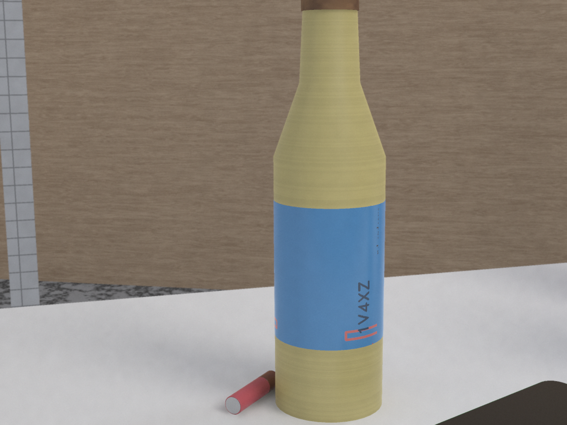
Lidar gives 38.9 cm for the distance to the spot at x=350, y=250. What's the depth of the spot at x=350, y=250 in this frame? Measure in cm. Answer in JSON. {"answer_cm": 38.9}
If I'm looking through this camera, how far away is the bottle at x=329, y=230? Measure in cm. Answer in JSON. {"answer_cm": 38.6}
